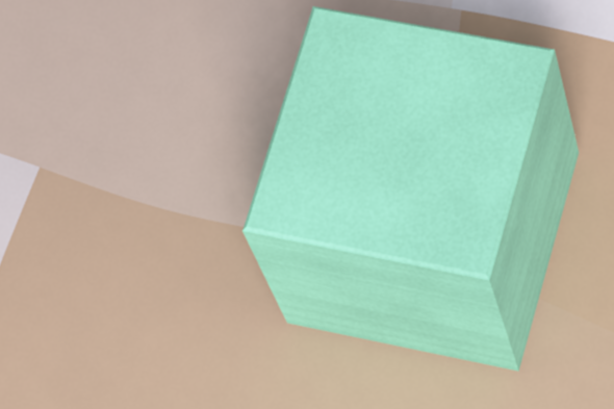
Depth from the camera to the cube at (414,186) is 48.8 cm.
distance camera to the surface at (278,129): 49.6 cm
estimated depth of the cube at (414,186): 48.8 cm
